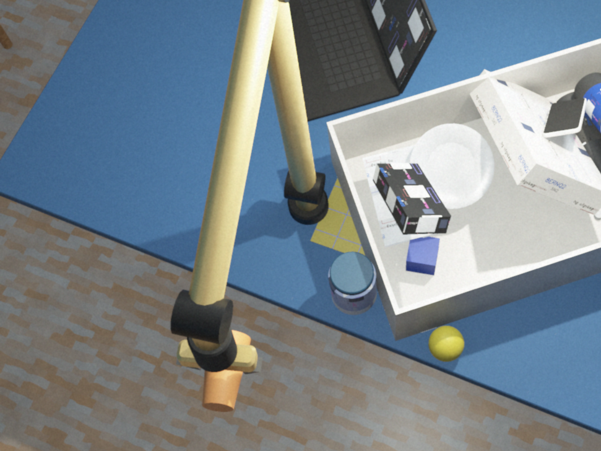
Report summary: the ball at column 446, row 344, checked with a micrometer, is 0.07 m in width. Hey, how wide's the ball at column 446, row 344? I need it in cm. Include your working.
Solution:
True size = 7.0 cm (given)
There's nothing to calculate: the width is 7.0 cm.
